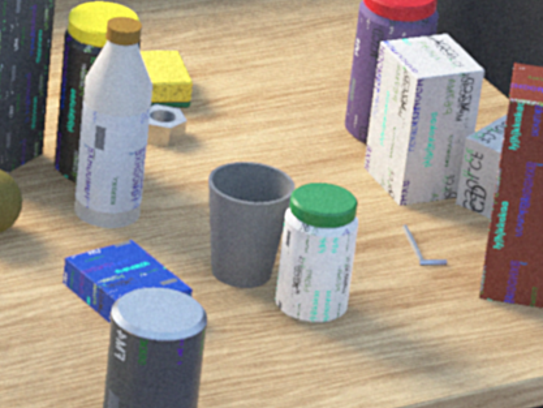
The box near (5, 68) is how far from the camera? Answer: 291 cm
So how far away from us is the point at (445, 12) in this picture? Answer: 351 cm
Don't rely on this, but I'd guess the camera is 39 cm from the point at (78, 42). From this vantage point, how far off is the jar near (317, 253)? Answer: 277 cm
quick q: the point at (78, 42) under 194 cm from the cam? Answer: no
